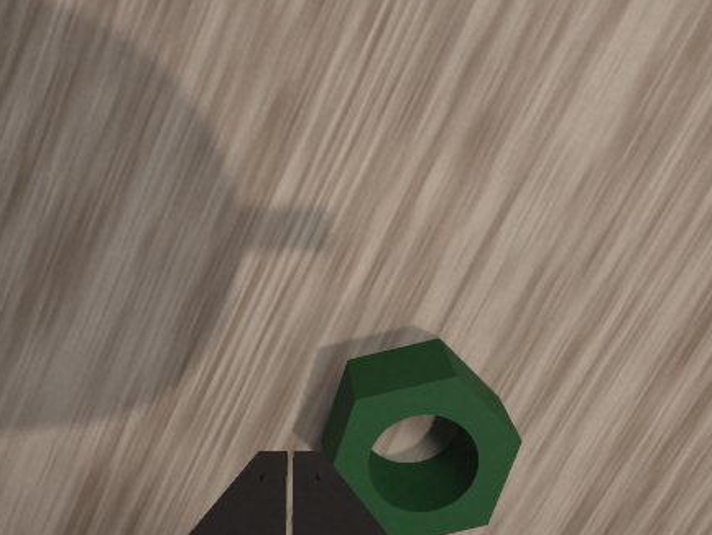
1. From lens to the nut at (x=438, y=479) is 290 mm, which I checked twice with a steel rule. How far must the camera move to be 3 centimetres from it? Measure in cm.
26 centimetres
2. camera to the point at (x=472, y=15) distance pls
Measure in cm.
25.5 centimetres
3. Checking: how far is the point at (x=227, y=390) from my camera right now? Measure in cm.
28.8 centimetres
